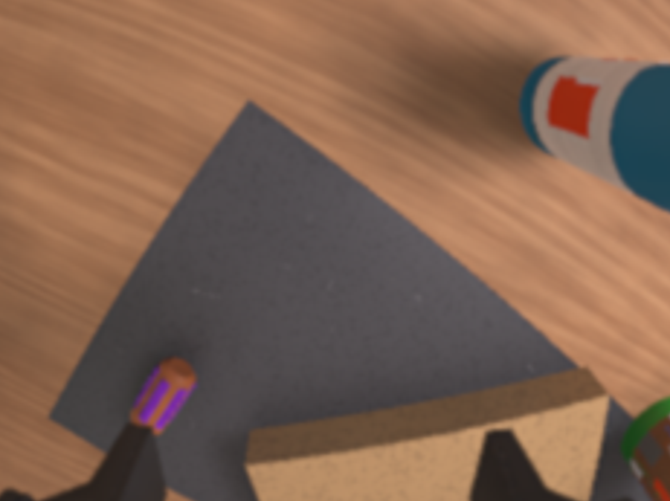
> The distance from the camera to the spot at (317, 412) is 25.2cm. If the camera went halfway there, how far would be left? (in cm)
12.6cm
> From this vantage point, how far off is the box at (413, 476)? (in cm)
23.5cm
